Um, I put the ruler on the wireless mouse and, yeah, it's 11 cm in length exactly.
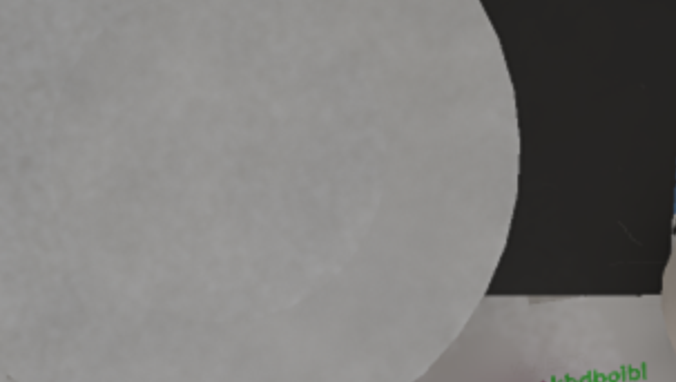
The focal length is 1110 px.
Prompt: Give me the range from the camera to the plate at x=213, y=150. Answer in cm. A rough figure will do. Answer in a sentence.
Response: The camera depth at the plate at x=213, y=150 is 45 cm.

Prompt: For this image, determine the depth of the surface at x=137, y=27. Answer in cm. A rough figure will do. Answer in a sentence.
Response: The camera depth at the surface at x=137, y=27 is 44 cm.

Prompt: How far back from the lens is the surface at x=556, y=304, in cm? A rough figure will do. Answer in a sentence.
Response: The surface at x=556, y=304 has a depth from the camera of 48 cm.

